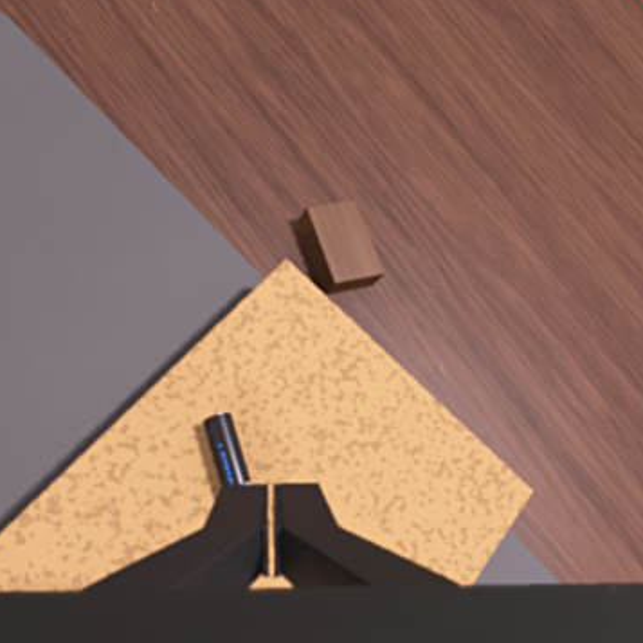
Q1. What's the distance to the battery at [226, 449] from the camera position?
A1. Somewhere near 0.262 m.

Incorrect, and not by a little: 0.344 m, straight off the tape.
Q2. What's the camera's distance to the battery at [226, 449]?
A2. From what you told me, 0.344 m.

